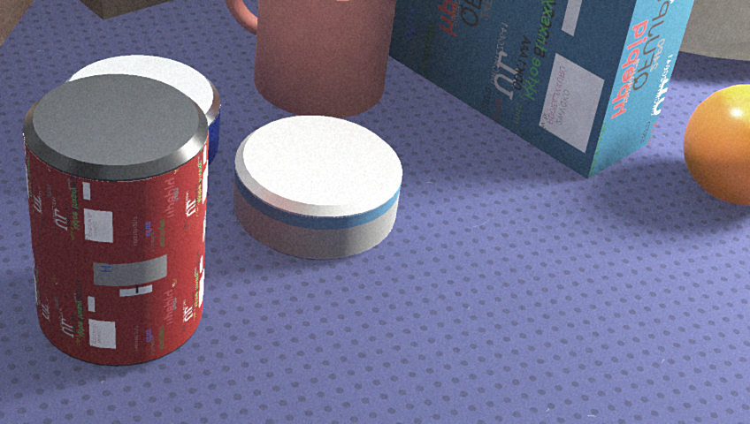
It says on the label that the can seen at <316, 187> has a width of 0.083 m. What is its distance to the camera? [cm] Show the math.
True span = 8.3 cm, as given
Opposite edges: (233, 183), (399, 191)
Apparent span = √((399 − 233)² + (191 − 183)²) = 166 px
Focal length ≈ 1220 px
Depth = focal length × true span / apparent span = 1220 × 8.3 / 166 = 61.0 cm
